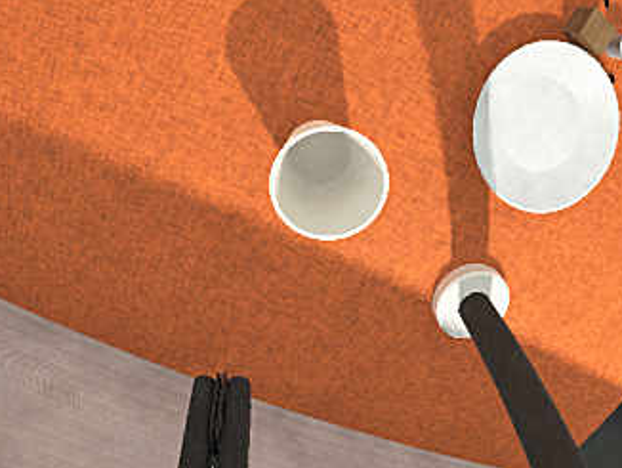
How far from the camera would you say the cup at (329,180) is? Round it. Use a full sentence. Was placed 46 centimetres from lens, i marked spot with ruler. The distance from the camera to the cup at (329,180) is 46 centimetres.
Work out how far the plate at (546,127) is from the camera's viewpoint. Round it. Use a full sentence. In camera coordinates, the plate at (546,127) has a depth of 45 centimetres.
